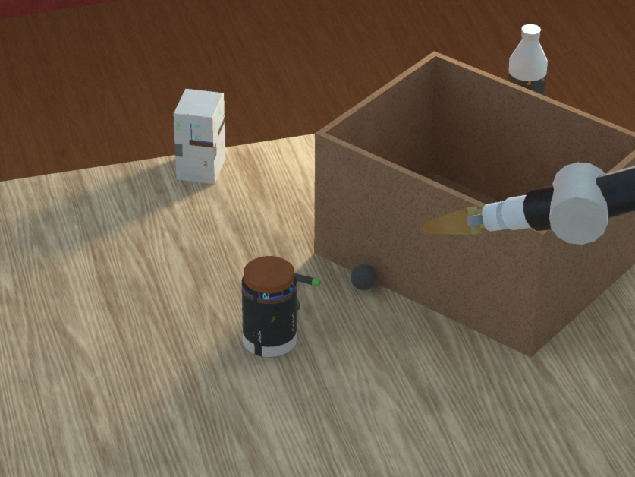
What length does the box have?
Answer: 0.15 m
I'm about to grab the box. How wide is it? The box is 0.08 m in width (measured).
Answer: 0.08 m
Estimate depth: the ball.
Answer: 2.82 m
